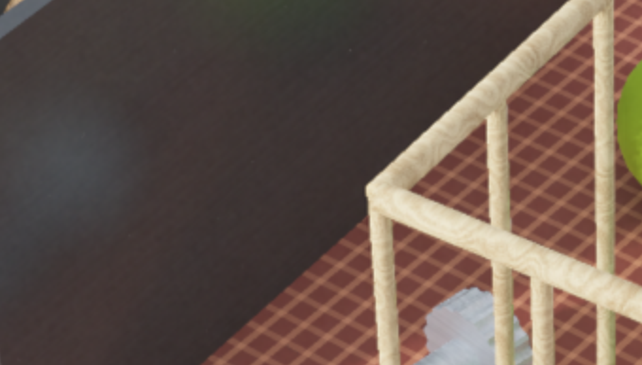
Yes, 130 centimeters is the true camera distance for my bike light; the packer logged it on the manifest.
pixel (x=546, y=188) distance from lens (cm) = 108.1
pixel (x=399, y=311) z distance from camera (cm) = 103.7
